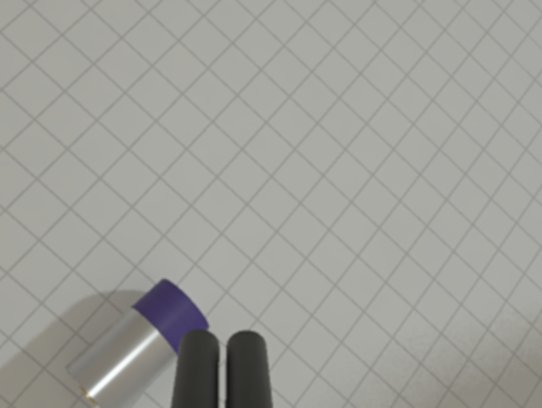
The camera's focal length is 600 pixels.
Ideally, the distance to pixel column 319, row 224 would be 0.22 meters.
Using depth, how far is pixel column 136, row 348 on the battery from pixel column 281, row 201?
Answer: approximately 0.12 meters
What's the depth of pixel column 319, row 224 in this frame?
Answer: approximately 0.34 meters
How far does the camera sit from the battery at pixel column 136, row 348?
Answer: approximately 0.26 meters
